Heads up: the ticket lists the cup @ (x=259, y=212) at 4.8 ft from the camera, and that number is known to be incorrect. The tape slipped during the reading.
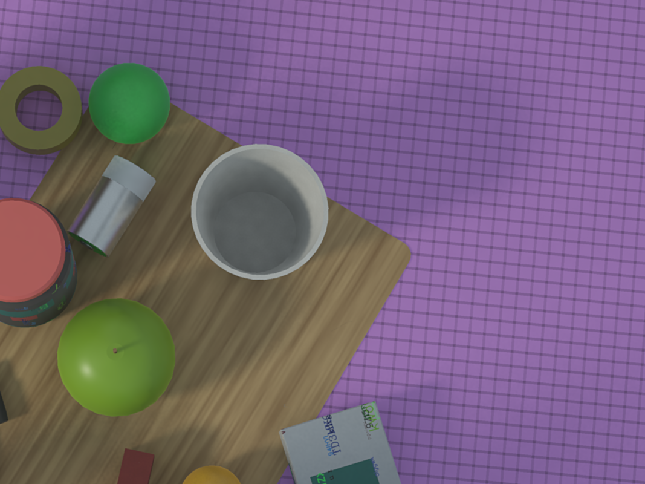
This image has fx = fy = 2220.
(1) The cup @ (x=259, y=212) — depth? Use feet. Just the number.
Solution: 5
